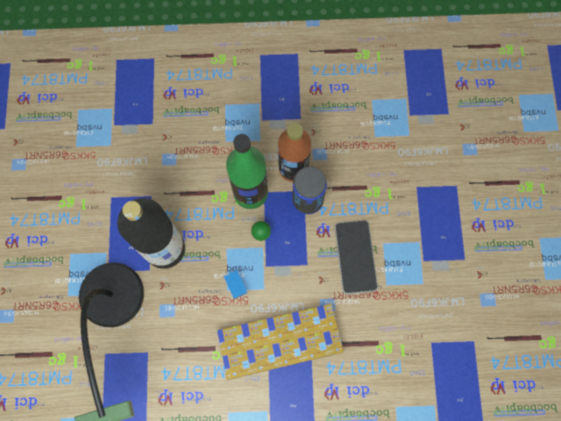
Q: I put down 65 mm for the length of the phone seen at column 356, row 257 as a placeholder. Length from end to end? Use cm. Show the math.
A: Distance from the camera ~ 136.4 cm
Edges: (351, 221), (360, 292)
Span in pixels = sqrt((360 - 351)**2 + (292 - 221)**2) = 72 px
Focal length ~ 640 px
Real span = distance from the camera * span in pixels / focal length = 136.4 * 72 / 640 = 15.3 cm
